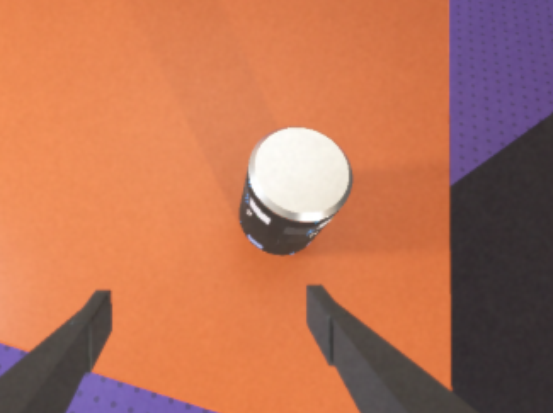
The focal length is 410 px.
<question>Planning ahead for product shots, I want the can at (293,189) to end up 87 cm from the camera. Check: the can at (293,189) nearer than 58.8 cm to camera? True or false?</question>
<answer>true</answer>
